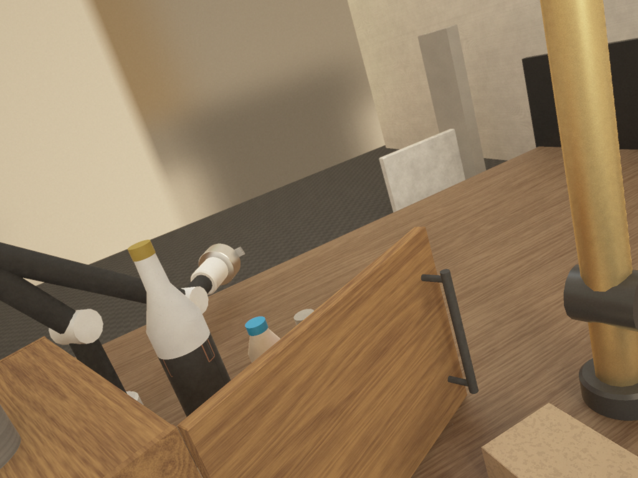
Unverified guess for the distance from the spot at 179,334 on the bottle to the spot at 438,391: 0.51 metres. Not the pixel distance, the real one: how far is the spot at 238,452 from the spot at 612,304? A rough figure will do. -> roughly 0.38 metres
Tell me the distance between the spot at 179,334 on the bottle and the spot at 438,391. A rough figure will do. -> roughly 0.33 metres
